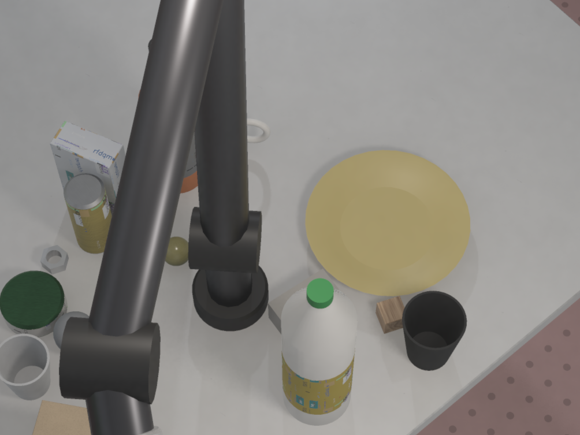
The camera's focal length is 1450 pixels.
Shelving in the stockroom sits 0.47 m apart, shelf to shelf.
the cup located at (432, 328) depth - 1.89 m
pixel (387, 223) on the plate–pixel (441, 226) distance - 0.07 m
